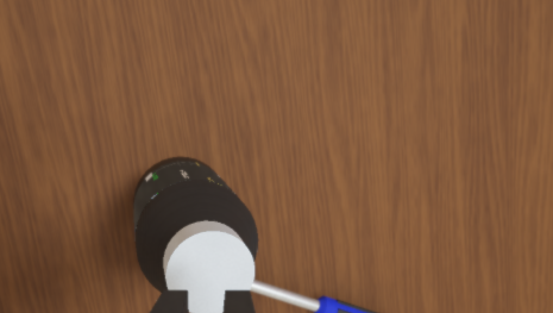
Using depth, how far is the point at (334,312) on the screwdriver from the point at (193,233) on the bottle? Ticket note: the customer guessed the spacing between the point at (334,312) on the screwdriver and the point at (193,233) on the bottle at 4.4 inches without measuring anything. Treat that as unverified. 5.8 inches
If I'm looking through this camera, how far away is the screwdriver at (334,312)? 11.7 inches
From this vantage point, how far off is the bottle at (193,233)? 6.9 inches
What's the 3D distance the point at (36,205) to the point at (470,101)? 9.4 inches
